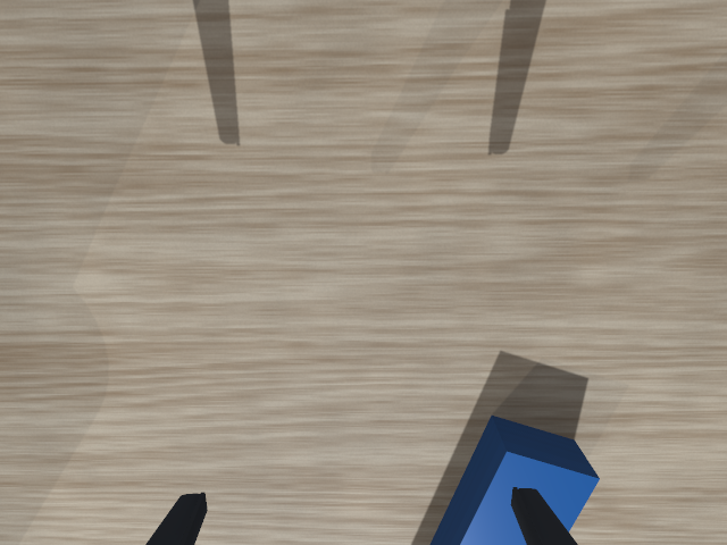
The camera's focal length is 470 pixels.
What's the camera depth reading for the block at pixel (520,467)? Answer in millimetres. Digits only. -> 172
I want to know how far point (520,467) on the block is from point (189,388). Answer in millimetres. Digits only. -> 133
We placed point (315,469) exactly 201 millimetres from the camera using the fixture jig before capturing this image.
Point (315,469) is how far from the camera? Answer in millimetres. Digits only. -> 201
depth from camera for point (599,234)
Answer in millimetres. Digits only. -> 169
